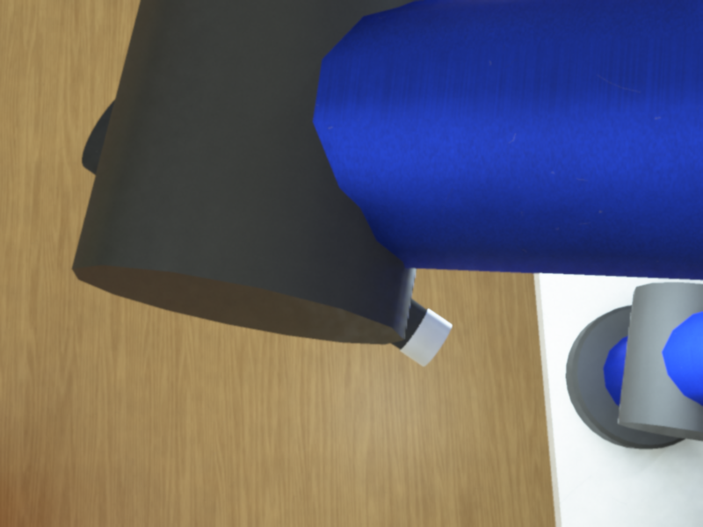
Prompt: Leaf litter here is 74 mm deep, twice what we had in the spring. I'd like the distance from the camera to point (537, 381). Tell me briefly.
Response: The z-distance from the camera to point (537, 381) is 1576 mm.

